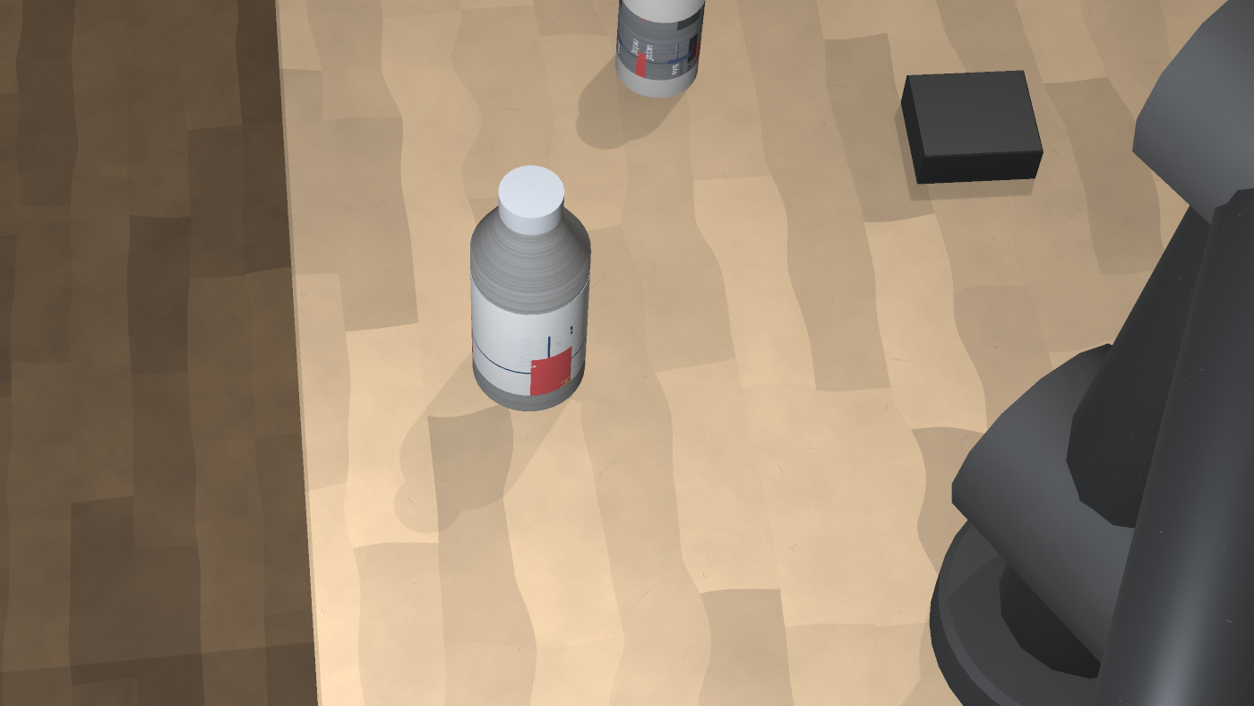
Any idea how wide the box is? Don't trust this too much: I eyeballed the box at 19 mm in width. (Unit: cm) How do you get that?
Distance ≈ 123.4 cm
Endpoints: (907, 130), (1035, 123)
Apparent size = √((1035 − 907)² + (130 − 123)²) = 128 px
Focal length ≈ 2300 px
Real size = distance × apparent size ÷ focal length = 123.4 × 128 ÷ 2300 = 6.9 cm
